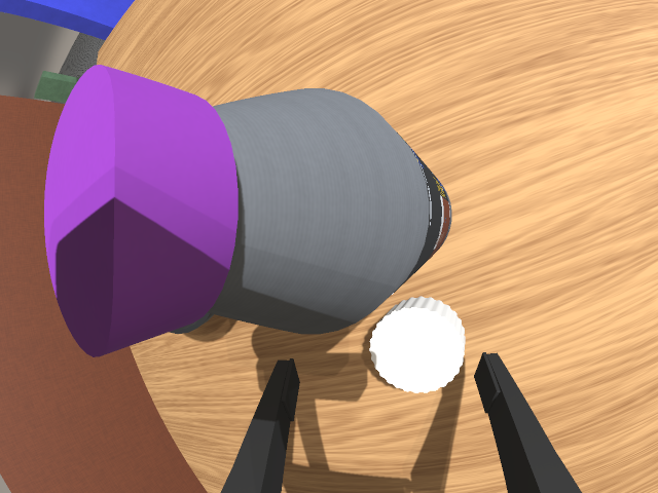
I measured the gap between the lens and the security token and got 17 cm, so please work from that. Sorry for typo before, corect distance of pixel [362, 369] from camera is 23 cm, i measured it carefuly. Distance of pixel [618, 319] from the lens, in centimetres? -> About 14 cm
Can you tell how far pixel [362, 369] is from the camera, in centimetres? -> 23 cm
